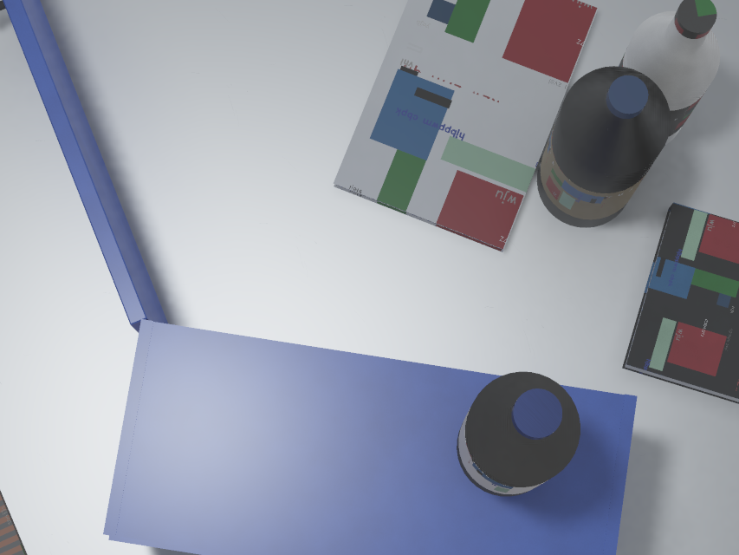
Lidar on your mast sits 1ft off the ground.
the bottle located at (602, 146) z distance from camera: 4.8ft
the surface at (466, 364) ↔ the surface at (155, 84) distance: 1.3ft
